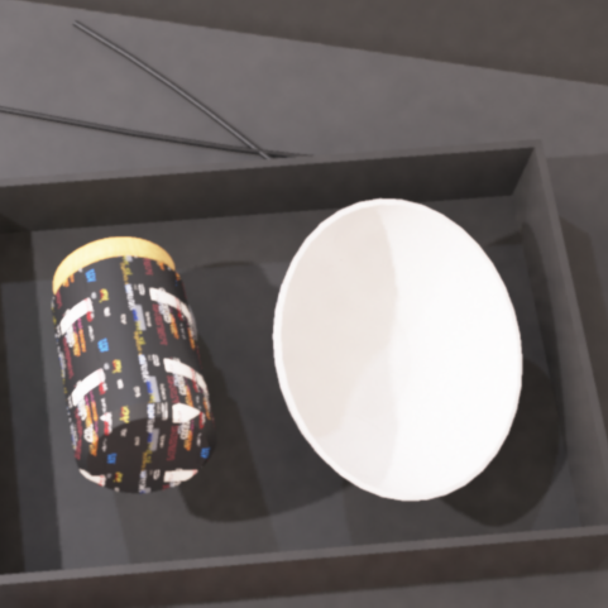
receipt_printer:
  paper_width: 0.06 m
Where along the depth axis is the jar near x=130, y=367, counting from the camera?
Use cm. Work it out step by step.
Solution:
Actual span ≈ 15.4 cm
Edges: (101, 240), (155, 490)
Apparent span = √((155 − 101)² + (490 − 240)²) = 256 px
Focal length ≈ 2170 px
Depth = focal length × actual span ÷ apparent span = 2170 × 15.4 ÷ 256 = 130.5 cm
